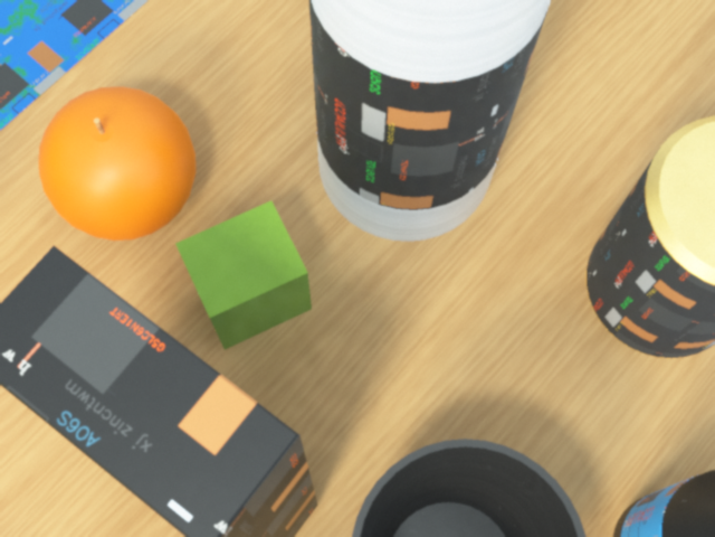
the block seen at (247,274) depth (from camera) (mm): 427
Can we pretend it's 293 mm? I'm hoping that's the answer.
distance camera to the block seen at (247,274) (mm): 427
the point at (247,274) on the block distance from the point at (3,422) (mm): 138
